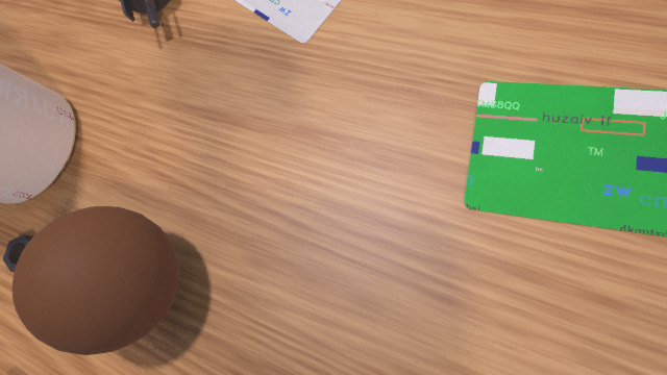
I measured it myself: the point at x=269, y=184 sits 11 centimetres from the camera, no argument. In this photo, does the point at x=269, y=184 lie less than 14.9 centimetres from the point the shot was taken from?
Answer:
Yes.
